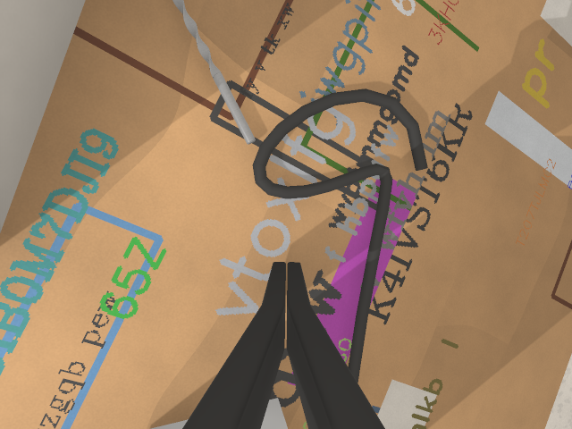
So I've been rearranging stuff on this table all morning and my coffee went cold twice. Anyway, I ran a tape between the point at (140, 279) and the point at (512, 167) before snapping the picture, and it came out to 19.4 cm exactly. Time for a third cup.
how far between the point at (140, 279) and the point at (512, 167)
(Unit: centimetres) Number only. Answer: 19.4
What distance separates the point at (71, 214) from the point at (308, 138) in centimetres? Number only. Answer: 9.5
